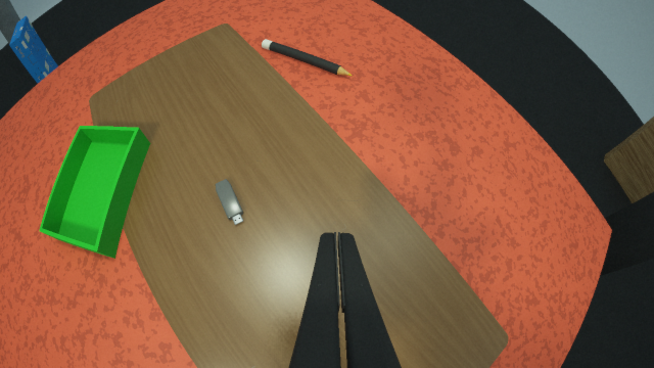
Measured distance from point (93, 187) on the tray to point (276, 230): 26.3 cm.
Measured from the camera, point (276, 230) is 29.9 cm away.
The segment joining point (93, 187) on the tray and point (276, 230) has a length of 26.3 cm.
